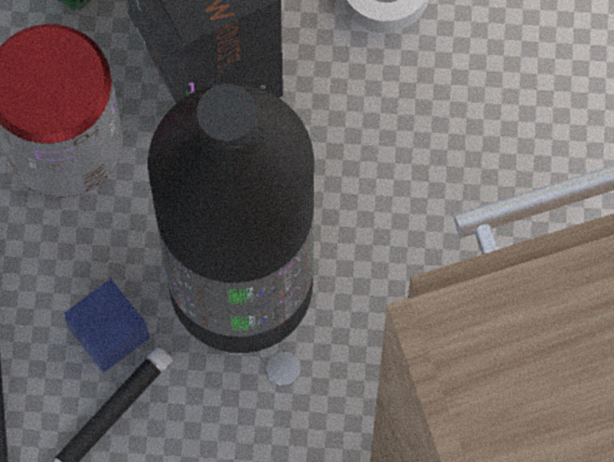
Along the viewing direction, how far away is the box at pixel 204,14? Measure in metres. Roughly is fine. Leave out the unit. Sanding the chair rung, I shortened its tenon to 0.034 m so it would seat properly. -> 1.5
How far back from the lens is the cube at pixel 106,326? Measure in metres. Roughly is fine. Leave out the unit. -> 1.6
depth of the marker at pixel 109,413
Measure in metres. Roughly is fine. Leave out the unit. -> 1.6
